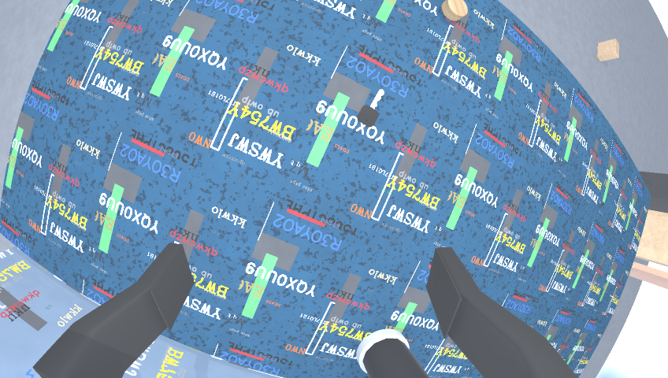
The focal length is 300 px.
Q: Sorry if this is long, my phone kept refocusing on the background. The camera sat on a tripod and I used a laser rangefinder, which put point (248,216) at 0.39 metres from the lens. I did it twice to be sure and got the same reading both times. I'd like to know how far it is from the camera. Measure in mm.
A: 390 millimeters
